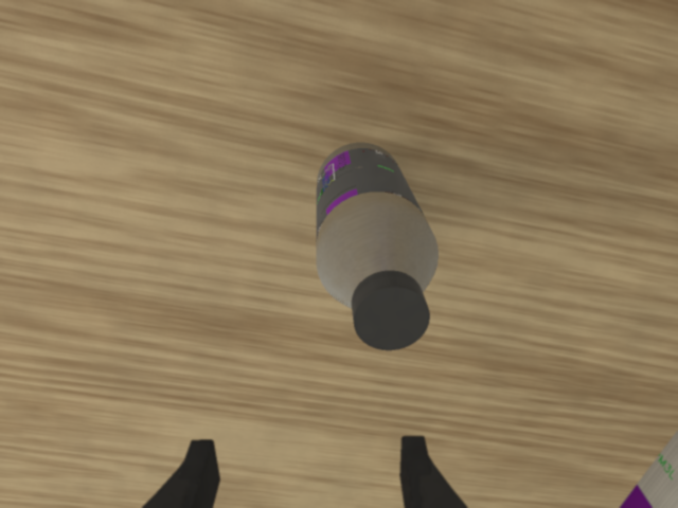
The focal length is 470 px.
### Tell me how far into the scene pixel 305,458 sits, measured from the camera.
Approximately 449 mm.

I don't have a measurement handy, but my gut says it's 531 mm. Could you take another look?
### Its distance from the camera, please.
Approximately 449 mm.

